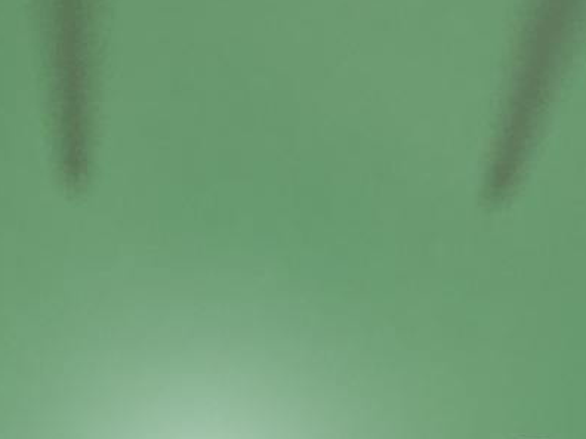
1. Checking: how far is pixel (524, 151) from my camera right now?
approximately 14.4 centimeters
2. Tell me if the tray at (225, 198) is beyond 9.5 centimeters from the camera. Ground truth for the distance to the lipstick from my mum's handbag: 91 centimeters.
yes
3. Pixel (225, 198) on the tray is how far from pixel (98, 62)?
approximately 4.8 centimeters
